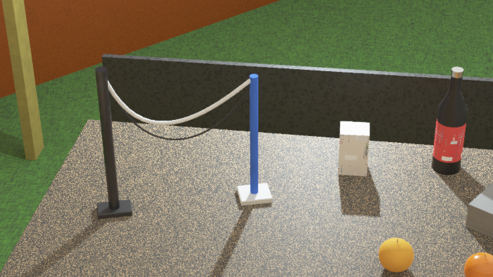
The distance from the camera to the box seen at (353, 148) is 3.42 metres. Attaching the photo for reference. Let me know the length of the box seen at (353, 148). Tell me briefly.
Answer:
0.2 metres end to end.
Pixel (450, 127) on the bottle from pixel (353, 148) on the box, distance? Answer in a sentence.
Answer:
It comes to 0.35 metres.
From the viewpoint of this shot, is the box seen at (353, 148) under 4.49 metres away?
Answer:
Yes
